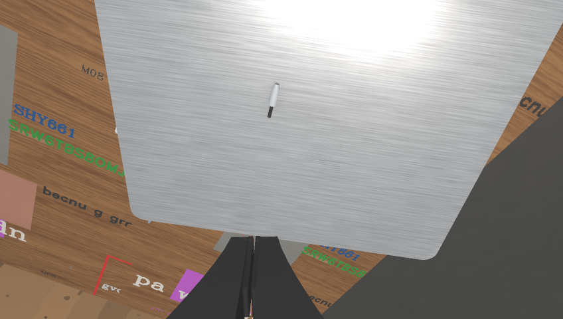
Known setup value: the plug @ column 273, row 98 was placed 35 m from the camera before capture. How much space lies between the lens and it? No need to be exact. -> I think there's been a mix-up: it looks like 35 centimeters, not 35 m.
